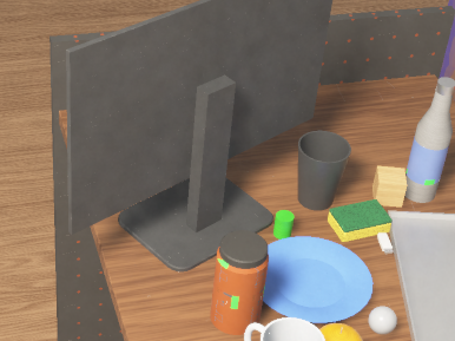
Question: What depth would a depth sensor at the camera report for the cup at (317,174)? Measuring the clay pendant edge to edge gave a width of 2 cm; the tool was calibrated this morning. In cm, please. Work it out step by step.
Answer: Actual size ≈ 7.4 cm
Endpoints: (299, 170), (343, 171)
Size in the image = √((343 − 299)² + (171 − 170)²) = 44 px
Focal length ≈ 1090 px
Distance = focal length × actual size ÷ size in the image = 1090 × 7.4 ÷ 44 = 183.3 cm
